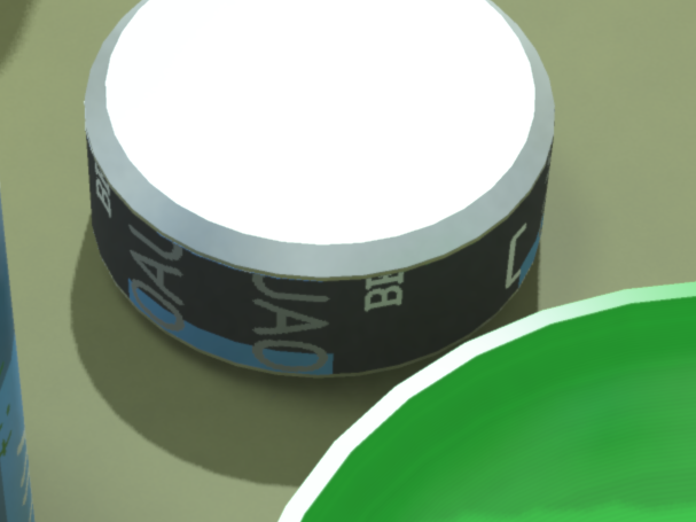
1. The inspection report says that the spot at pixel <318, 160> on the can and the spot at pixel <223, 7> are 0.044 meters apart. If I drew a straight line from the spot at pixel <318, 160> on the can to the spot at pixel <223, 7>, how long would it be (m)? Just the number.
0.044
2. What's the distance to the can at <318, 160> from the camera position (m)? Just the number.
0.469
